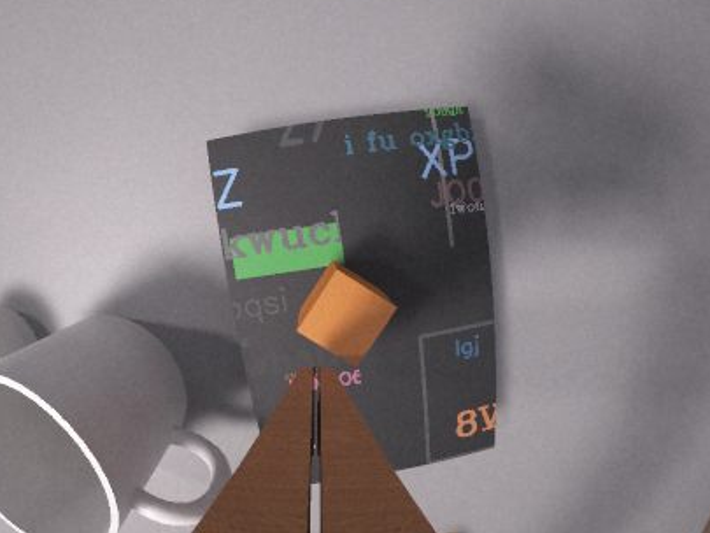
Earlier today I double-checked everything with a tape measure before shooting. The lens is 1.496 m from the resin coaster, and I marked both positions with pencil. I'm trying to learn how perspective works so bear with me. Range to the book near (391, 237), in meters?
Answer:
0.17 m
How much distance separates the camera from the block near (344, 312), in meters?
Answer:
0.138 m
